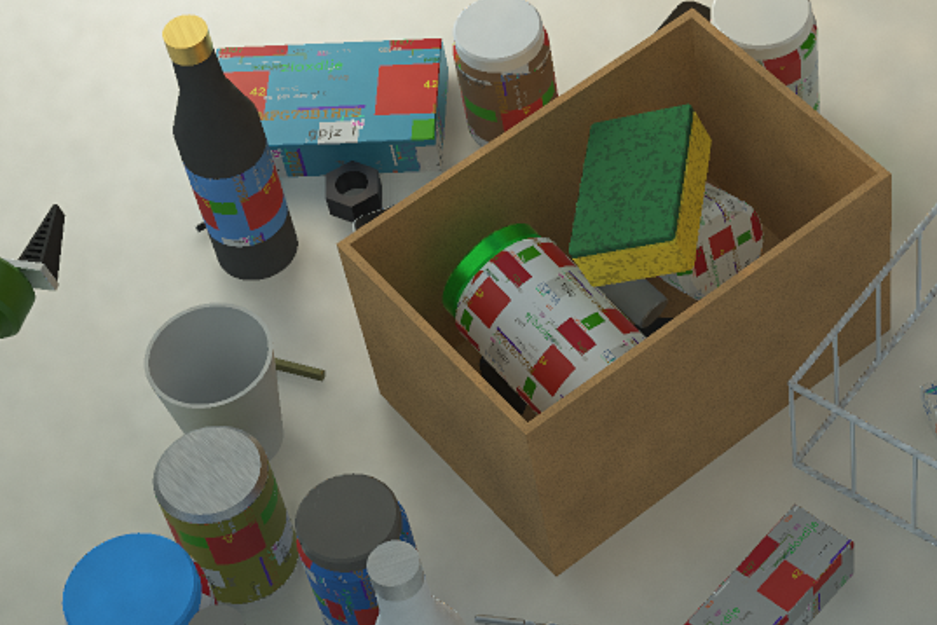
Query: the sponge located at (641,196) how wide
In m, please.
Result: 0.08 m
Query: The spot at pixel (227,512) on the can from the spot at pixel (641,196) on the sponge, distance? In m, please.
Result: 0.33 m
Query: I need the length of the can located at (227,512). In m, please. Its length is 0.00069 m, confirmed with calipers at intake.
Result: About 0.12 m, going by the photo. Is 0.00069 m a typo?
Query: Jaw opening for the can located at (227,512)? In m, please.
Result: 0.07 m
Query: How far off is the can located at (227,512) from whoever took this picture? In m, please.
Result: 1.58 m
